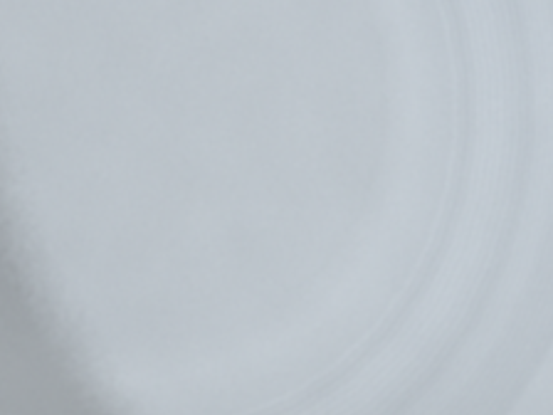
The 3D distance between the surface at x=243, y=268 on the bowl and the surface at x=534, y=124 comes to 0.049 m.
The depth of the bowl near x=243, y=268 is 0.14 m.
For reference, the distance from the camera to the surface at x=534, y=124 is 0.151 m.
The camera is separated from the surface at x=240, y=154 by 0.142 m.
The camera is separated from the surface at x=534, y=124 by 0.151 m.
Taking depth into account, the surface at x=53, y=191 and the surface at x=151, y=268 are 0.016 m apart.
